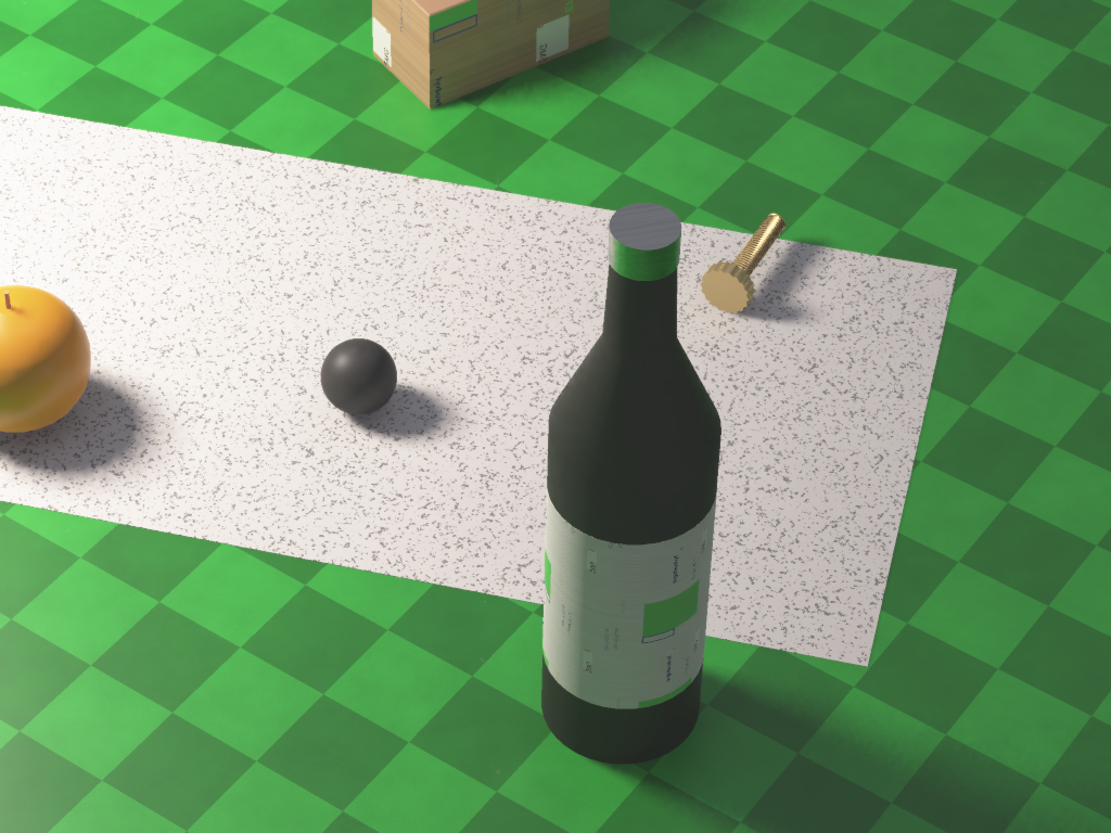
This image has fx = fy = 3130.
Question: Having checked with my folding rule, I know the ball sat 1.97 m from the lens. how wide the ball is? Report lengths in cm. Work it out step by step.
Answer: Distance from the camera ≈ 197.0 cm (as stated)
Opposite edges: (320, 376), (396, 376)
Size in pixels = 396 − 320 = 76 px
Actual size = distance from the camera × size in pixels / focal length = 197.0 × 76 / 3130 = 4.8 cm
